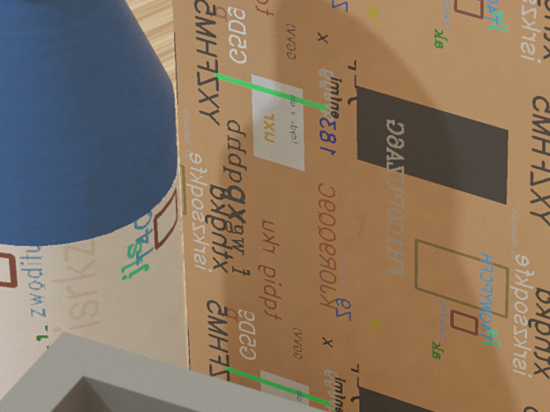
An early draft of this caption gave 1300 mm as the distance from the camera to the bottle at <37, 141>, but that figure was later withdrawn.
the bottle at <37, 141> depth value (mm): 593
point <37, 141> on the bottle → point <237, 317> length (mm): 116
